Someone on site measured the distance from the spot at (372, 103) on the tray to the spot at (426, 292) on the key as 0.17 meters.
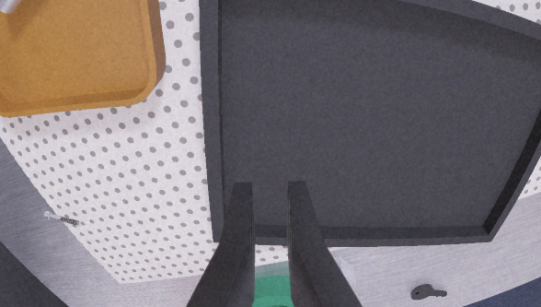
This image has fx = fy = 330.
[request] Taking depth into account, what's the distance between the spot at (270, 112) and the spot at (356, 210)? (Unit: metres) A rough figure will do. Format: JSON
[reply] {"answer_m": 0.07}
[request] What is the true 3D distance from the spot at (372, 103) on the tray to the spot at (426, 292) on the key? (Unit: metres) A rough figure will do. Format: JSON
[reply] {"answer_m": 0.17}
